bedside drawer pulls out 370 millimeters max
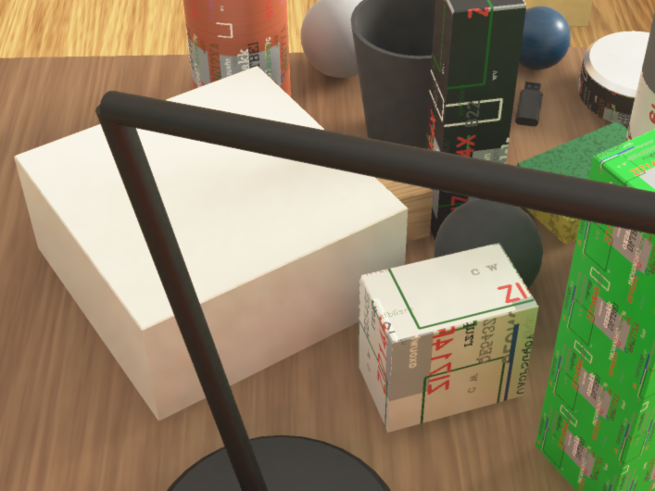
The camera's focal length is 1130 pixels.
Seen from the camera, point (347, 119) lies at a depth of 847 millimeters.
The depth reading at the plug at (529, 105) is 846 millimeters.
